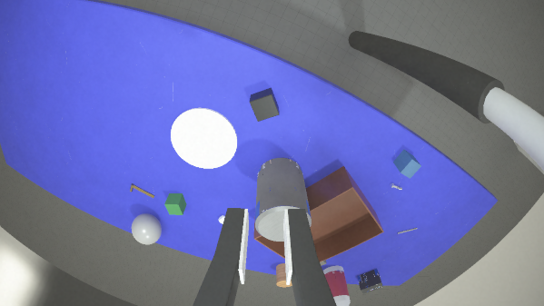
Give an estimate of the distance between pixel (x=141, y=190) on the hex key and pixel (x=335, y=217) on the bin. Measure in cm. 38.9
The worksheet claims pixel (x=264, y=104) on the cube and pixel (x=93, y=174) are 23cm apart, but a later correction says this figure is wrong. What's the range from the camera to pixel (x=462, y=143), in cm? 124.1
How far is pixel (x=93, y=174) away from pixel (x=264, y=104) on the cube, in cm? 39.1
